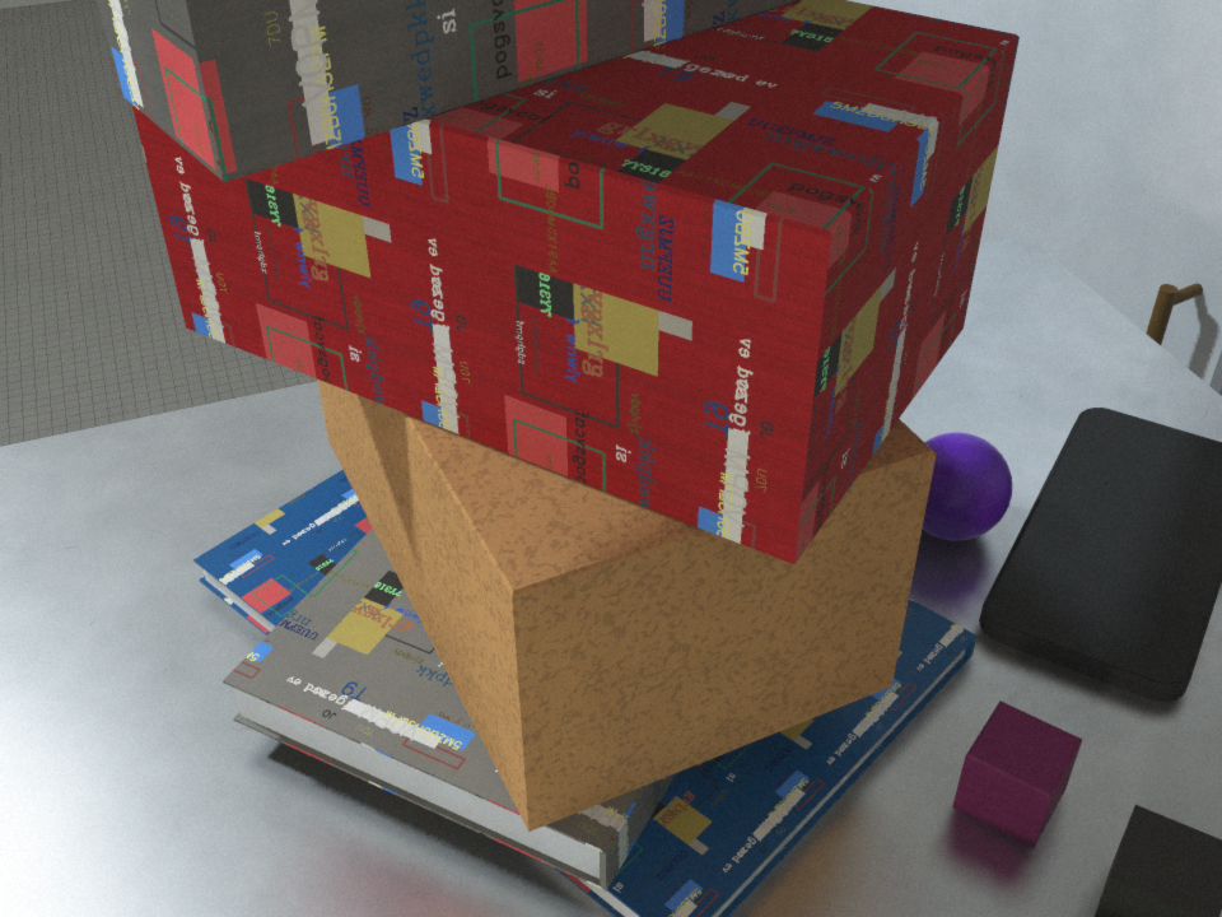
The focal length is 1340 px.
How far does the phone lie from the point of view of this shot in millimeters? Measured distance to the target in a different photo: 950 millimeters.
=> 482 millimeters.
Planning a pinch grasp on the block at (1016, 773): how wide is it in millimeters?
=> 29 millimeters.
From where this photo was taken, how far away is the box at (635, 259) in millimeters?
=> 288 millimeters.
